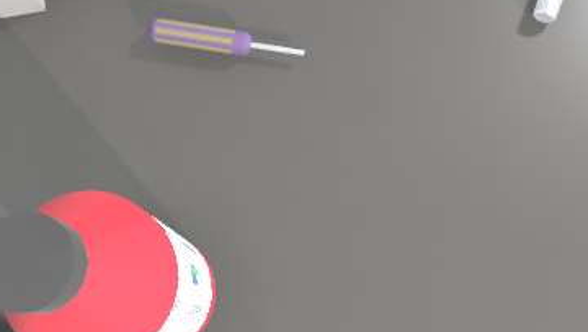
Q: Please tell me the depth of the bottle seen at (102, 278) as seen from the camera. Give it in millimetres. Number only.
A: 217
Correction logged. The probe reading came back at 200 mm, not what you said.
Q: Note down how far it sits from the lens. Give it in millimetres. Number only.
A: 200
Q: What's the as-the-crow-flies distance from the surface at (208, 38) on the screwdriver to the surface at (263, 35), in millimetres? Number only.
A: 32
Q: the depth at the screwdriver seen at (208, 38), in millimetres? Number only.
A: 356
